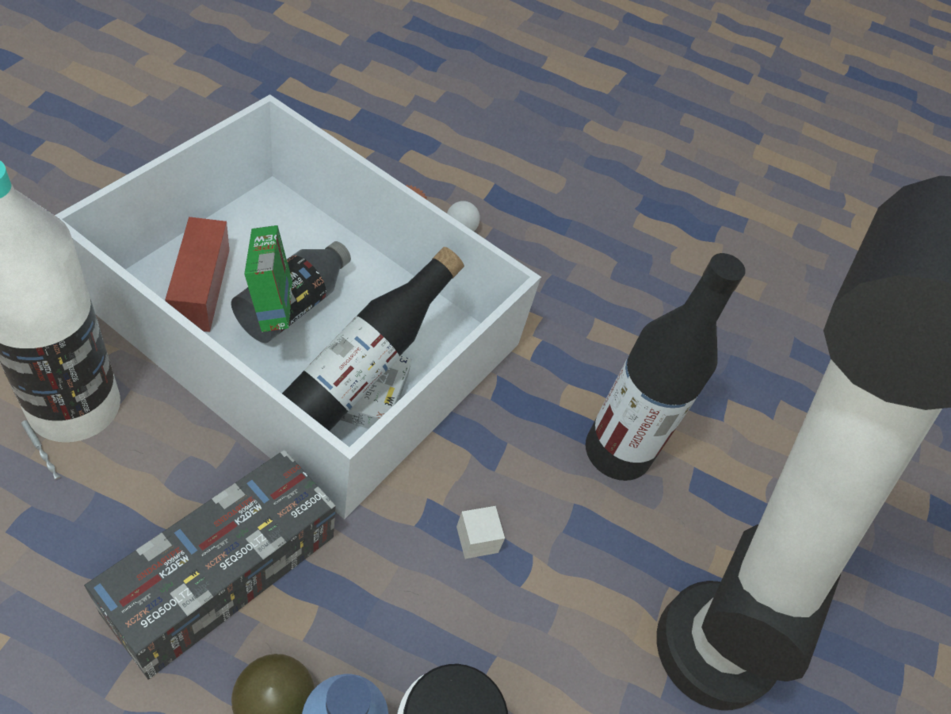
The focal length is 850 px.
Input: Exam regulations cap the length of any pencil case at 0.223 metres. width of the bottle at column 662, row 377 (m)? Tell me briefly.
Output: It measures about 0.073 metres.
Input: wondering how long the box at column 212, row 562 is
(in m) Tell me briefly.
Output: Somewhere around 0.201 metres.
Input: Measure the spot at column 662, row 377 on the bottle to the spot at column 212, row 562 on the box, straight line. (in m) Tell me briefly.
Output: They're about 0.424 metres apart.
